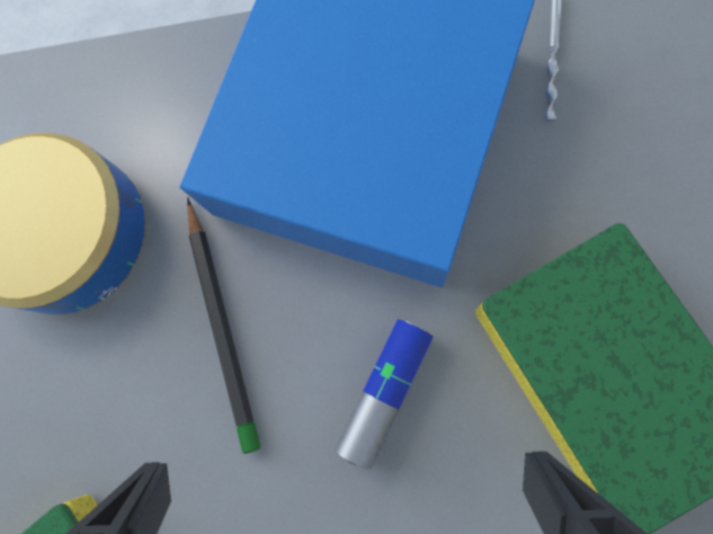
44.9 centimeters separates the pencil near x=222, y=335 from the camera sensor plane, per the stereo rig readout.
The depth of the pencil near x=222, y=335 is 44.9 centimeters.
